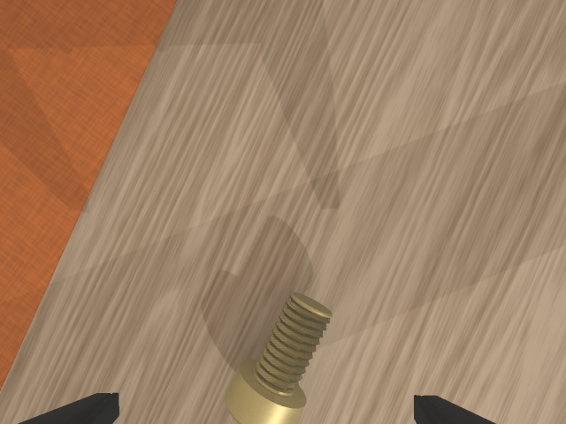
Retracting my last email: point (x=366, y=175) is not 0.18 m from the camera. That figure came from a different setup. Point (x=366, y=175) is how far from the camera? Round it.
Relative to the camera, point (x=366, y=175) sits at a depth of 0.16 m.
